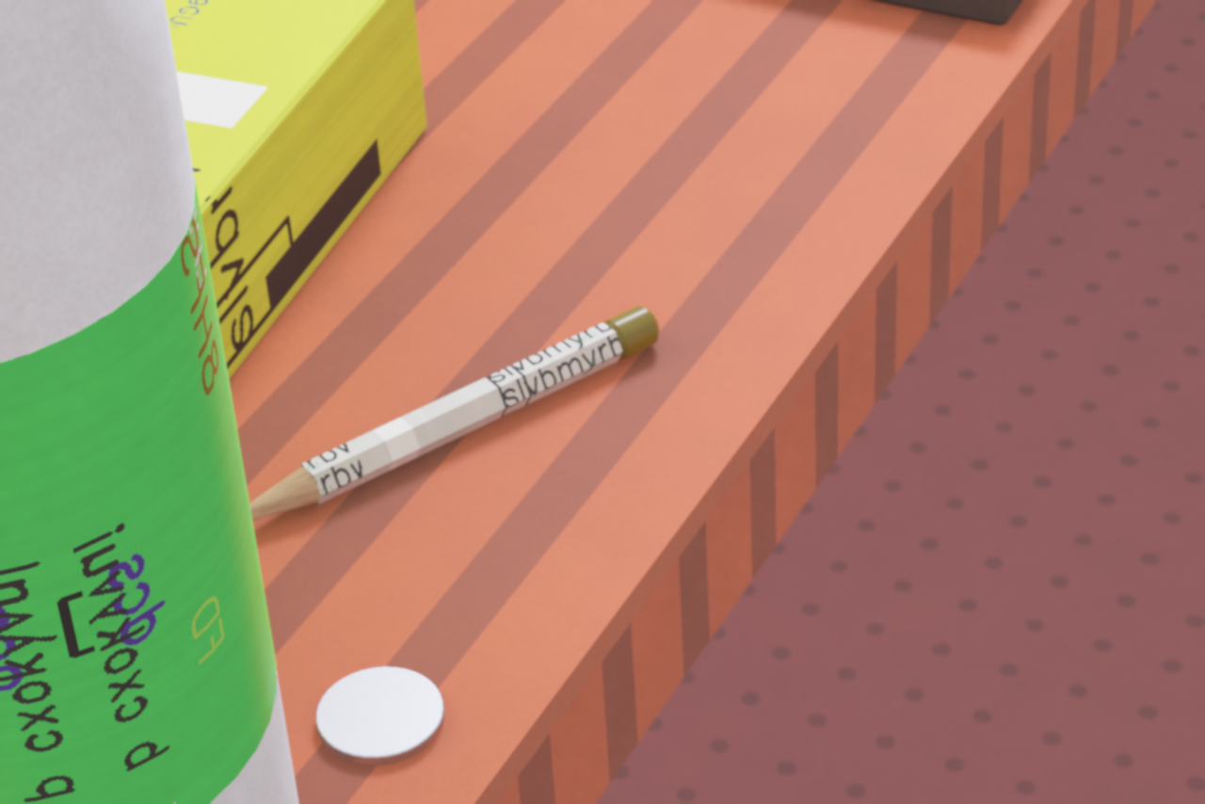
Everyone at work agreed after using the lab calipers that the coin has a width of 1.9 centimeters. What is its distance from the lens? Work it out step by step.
Real span ~ 1.9 cm, as given
Endpoints: (316, 716), (443, 716)
Apparent span = 443 - 316 = 127 px
Focal length ~ 2770 px
Depth = focal length * real span / apparent span = 2770 * 1.9 / 127 = 41.4 cm
